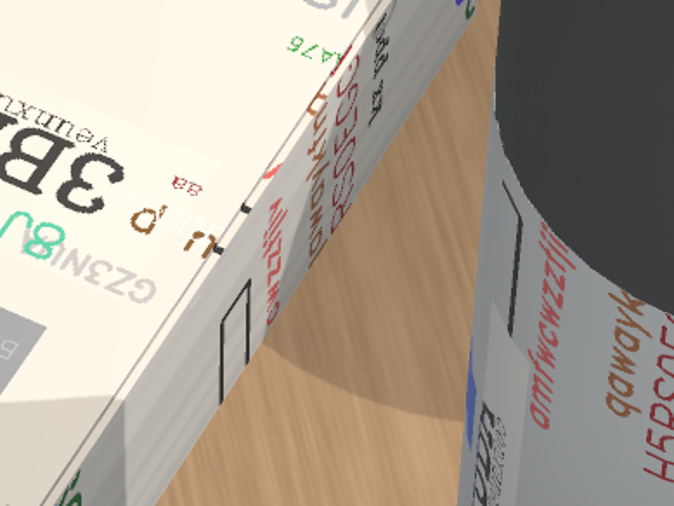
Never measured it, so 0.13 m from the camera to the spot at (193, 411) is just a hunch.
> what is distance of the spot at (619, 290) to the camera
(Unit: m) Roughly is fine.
About 0.41 m.
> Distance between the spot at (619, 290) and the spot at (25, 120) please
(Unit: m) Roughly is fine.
About 0.14 m.
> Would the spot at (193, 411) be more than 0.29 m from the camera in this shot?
Yes.
